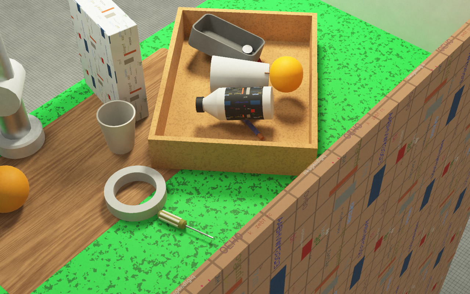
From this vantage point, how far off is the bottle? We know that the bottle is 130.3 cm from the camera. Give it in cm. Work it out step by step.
Depth ≈ 130.3 cm (as stated)
There's nothing to calculate: the depth is 130.3 cm.
